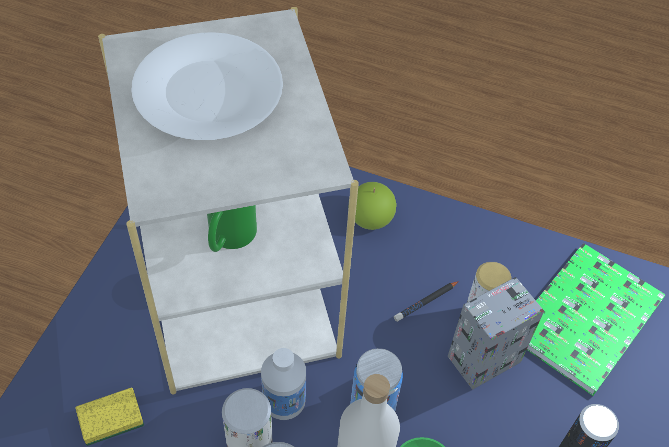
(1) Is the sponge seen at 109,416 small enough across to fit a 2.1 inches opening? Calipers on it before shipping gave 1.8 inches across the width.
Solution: yes
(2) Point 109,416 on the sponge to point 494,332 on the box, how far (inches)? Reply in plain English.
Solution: The direct distance between point 109,416 on the sponge and point 494,332 on the box works out to 17 inches.
